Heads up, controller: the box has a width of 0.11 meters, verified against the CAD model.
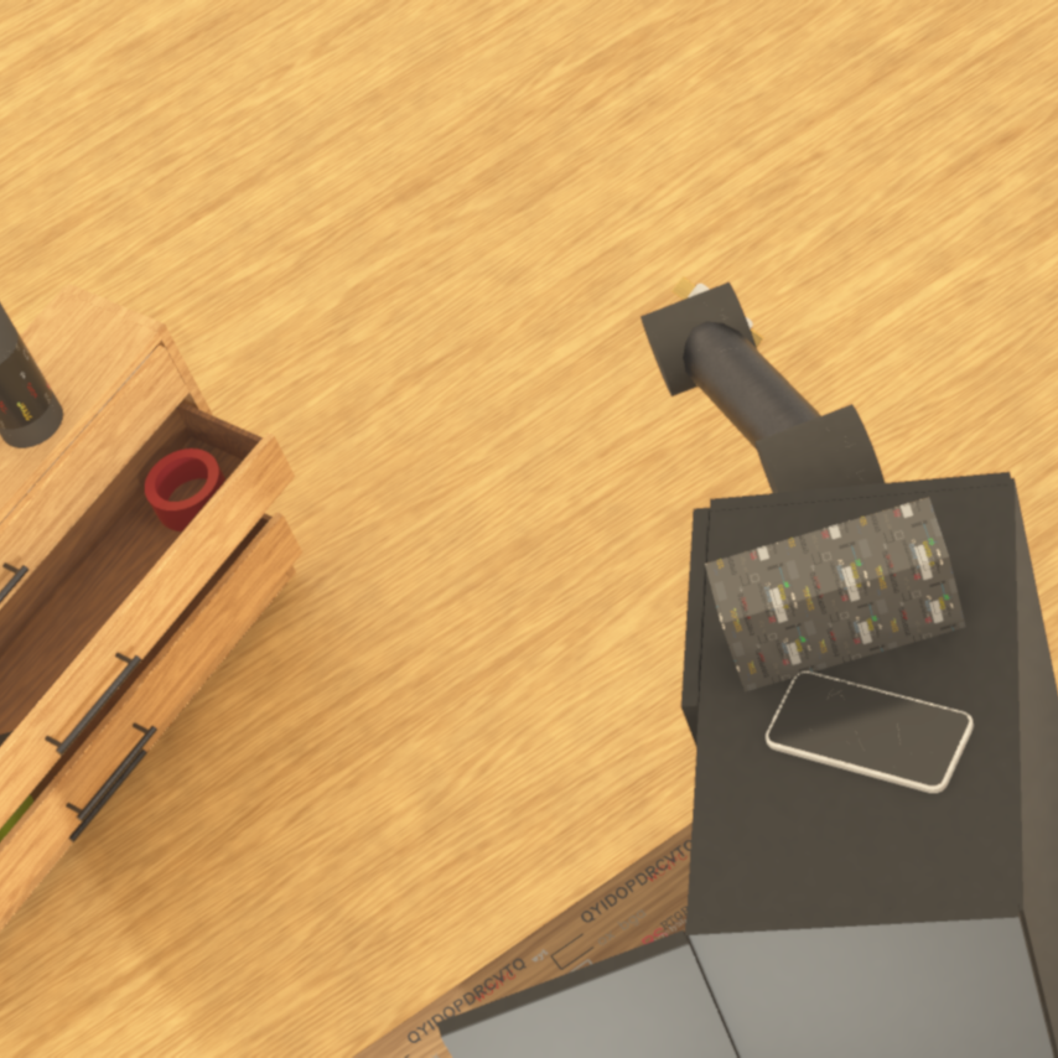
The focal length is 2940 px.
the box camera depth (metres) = 2.26
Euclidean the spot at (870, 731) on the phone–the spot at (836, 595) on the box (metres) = 0.11
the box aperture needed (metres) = 0.11
